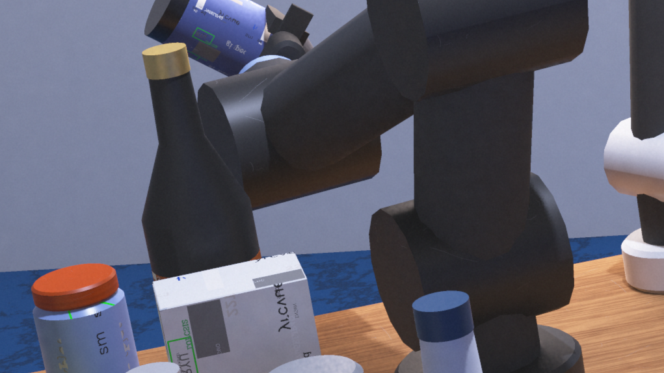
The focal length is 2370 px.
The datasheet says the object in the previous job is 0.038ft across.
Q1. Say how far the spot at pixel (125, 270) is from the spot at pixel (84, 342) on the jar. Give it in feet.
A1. 9.9ft

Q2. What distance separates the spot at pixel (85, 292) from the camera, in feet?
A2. 5.6ft

